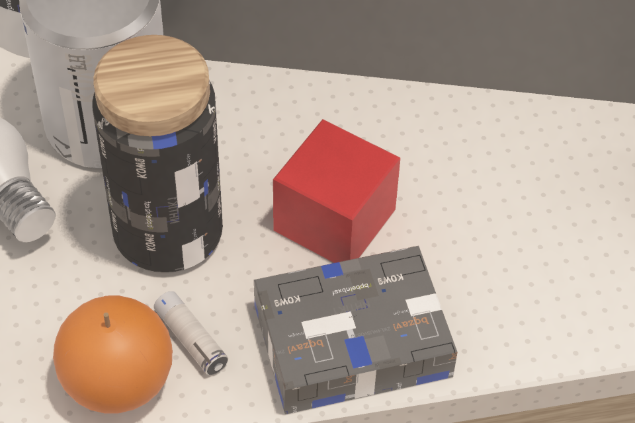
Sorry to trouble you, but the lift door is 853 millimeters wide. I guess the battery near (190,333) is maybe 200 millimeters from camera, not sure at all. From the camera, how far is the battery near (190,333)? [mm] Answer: 794
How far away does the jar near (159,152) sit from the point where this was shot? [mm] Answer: 741
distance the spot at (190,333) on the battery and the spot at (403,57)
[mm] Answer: 222
